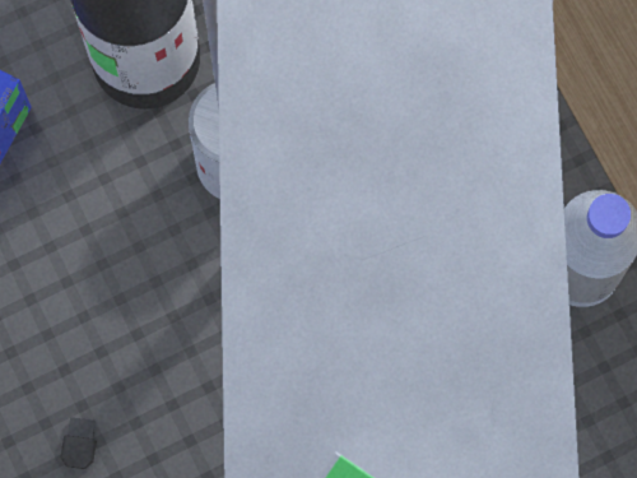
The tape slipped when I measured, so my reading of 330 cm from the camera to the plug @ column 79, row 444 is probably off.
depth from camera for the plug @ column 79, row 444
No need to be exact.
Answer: 166 cm
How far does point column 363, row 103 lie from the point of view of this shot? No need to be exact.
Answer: 106 cm
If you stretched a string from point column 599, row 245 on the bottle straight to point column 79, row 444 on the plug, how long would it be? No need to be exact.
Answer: 43 cm
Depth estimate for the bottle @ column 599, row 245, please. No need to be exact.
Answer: 156 cm
